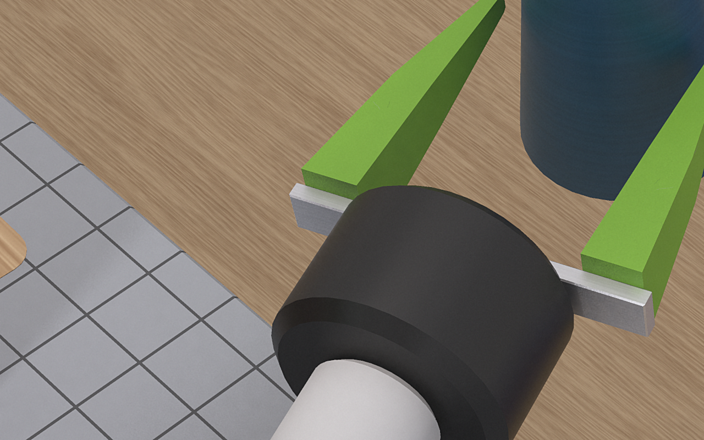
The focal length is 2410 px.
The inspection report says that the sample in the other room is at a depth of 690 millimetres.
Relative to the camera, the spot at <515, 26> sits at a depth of 1894 millimetres.
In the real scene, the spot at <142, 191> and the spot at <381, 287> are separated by 1087 millimetres, point to point.
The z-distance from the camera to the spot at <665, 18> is 768 millimetres.
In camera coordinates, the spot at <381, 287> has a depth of 689 millimetres.
